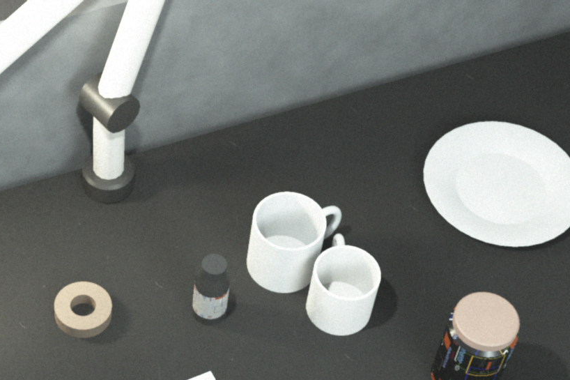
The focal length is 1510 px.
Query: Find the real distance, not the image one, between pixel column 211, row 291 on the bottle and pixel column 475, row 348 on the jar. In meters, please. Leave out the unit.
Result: 0.32
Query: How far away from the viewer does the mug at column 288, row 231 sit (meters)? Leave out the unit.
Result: 1.93
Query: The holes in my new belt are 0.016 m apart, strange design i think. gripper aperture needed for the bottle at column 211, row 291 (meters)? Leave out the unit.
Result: 0.04
